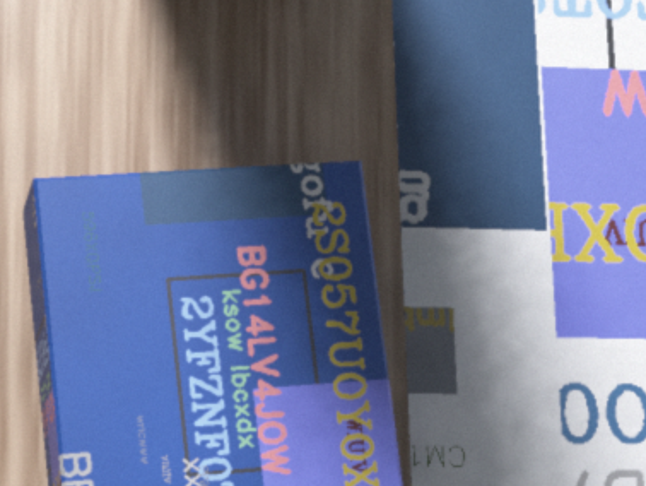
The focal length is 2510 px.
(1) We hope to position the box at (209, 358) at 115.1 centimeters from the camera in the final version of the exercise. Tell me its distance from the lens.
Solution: 53.1 centimeters
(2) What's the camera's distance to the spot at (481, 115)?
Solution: 58.8 centimeters
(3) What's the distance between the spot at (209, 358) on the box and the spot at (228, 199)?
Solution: 3.6 centimeters
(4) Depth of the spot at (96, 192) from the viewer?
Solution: 53.6 centimeters
